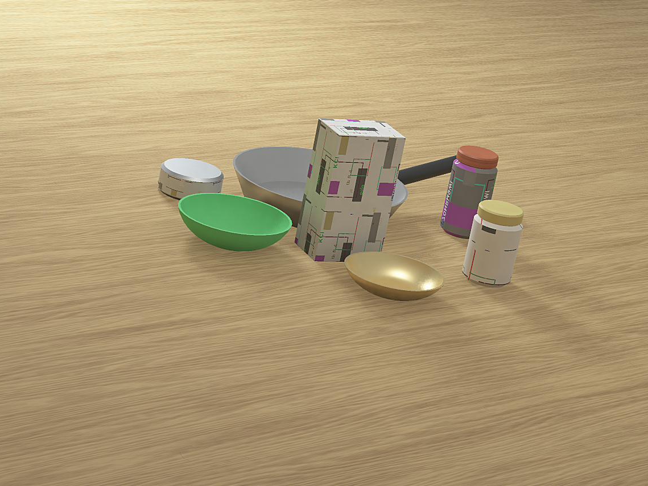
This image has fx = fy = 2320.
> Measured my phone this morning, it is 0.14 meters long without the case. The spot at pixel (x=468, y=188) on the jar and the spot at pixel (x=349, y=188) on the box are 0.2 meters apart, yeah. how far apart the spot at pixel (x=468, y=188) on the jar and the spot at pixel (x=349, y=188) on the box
0.2 meters.
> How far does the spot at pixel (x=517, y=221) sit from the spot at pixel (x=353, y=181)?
0.17 meters.
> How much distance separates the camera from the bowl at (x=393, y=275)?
2.37 meters.
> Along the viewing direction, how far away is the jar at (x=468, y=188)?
2.51 meters.
